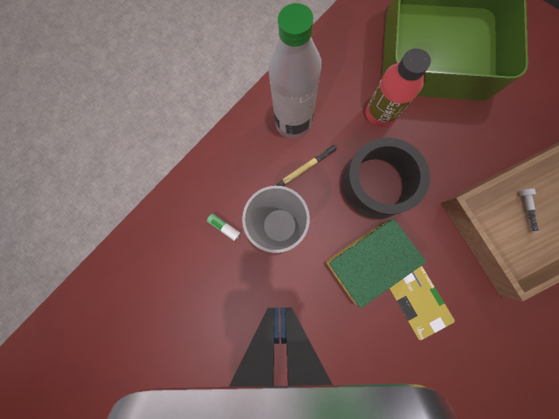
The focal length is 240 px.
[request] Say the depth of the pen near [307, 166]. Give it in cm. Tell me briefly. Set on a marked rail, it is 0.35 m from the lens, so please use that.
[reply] 35 cm, going by the figure you gave.
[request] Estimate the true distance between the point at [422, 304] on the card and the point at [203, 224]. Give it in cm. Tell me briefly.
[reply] I get 32 cm.
